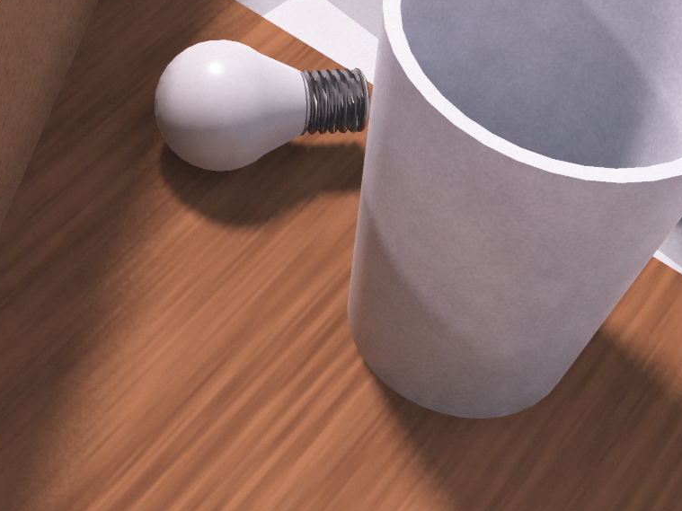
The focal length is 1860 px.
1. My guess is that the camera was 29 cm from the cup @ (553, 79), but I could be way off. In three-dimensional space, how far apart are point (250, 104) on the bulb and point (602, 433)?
9.6 cm
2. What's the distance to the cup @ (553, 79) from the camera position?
35.9 cm
